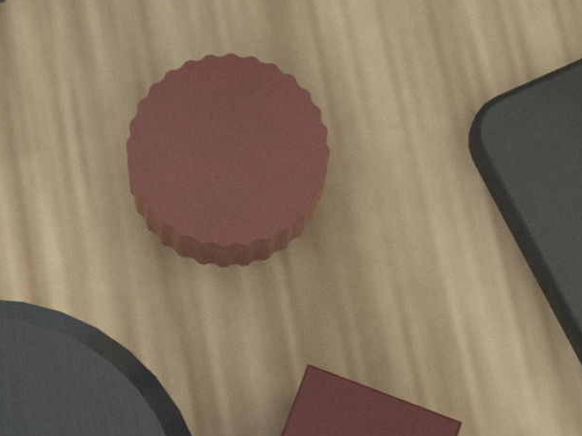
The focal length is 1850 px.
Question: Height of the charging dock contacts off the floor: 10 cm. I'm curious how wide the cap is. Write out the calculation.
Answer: Depth ≈ 40.6 cm
Edges: (127, 165), (329, 155)
Size in the image = sqrt((329 - 127)^2 + (165 - 155)^2) = 202 px
True size = depth * size in the image / focal length = 40.6 * 202 / 1850 = 4.4 cm
